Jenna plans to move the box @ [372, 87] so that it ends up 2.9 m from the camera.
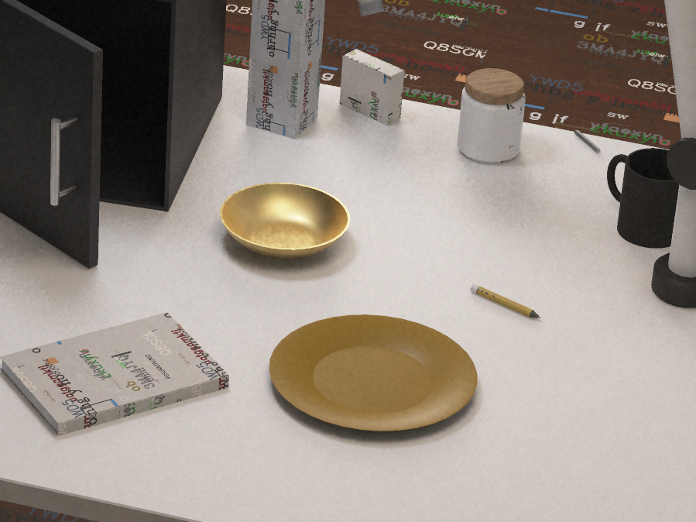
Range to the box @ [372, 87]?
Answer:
3.89 m.
